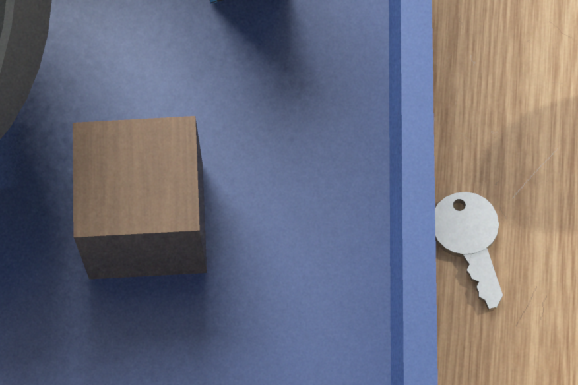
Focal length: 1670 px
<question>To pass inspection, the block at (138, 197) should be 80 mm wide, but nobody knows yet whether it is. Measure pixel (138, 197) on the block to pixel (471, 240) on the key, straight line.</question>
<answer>106 mm</answer>
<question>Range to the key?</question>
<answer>515 mm</answer>
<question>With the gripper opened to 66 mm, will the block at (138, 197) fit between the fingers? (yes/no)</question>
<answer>Yes</answer>
